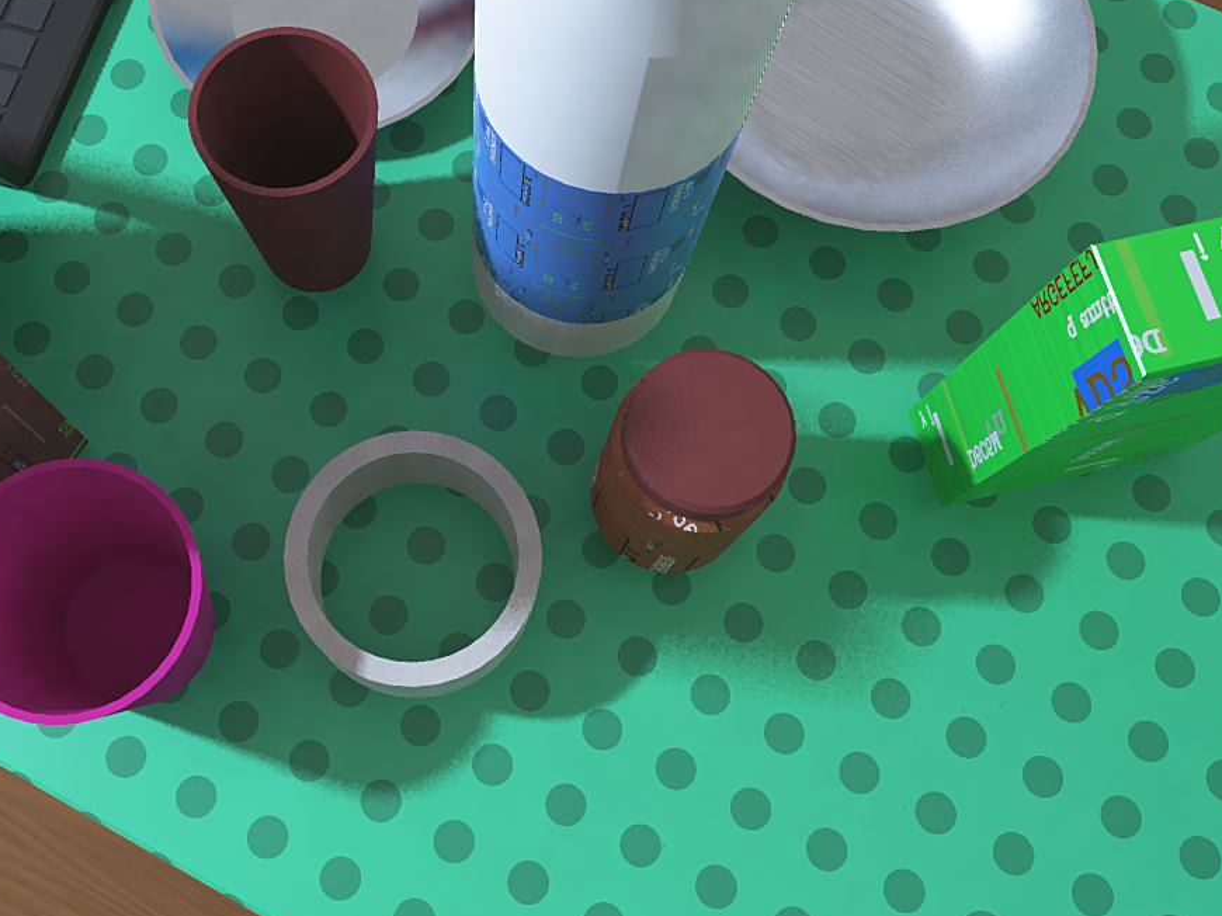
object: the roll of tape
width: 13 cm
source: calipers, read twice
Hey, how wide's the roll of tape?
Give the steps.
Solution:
Actual size ≈ 13.0 cm (from the question)
There's nothing to calculate: the width is 13.0 cm.
